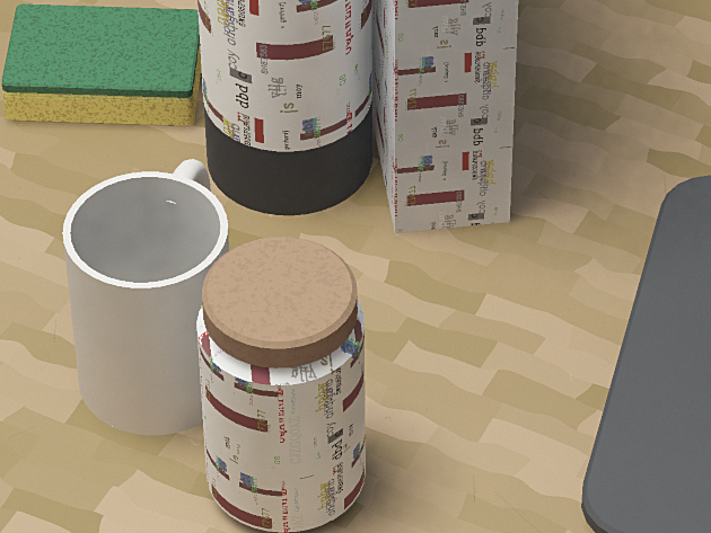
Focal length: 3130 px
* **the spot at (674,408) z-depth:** 1.31 meters.
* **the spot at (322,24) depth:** 1.33 meters.
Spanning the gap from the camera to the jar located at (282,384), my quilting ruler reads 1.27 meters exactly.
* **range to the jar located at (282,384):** 1.27 meters.
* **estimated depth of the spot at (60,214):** 1.48 meters.
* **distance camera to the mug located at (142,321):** 1.33 meters.
